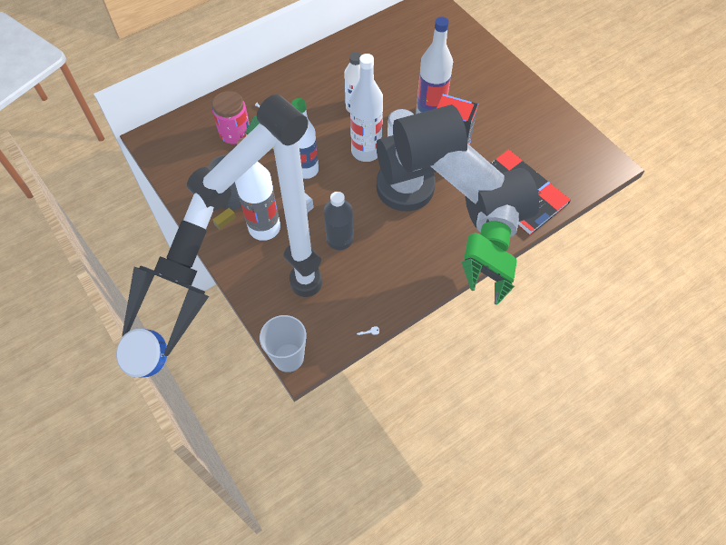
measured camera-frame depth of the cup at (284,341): 140.5cm.
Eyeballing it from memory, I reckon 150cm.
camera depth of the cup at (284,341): 140.5cm.
